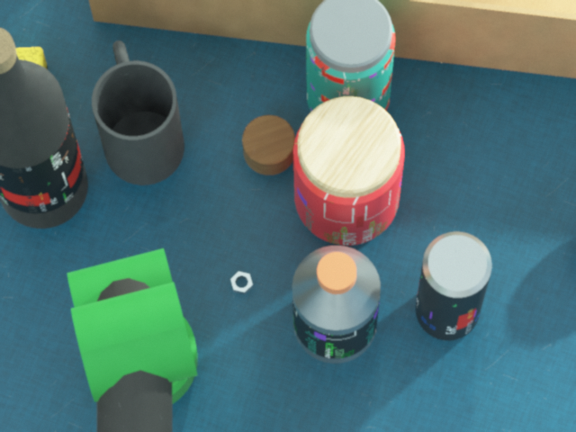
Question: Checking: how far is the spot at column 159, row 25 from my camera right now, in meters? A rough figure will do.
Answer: About 1.8 metres

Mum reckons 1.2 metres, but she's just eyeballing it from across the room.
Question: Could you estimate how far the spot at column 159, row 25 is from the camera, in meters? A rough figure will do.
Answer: About 1.8 metres

